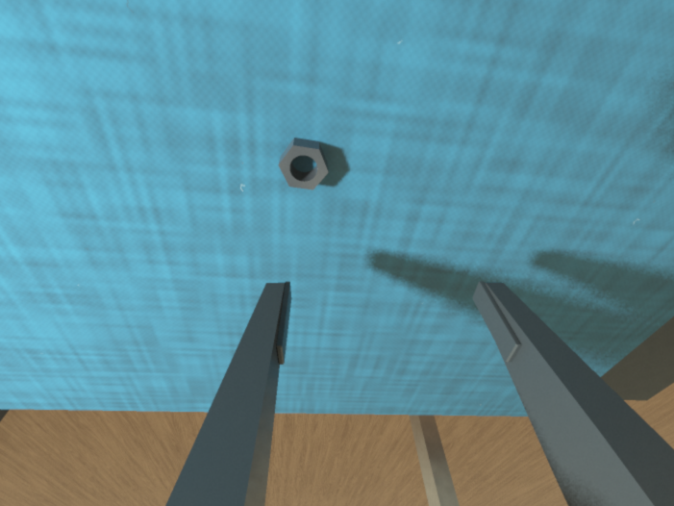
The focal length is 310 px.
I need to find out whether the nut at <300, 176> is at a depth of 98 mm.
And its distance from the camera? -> ~121 mm.
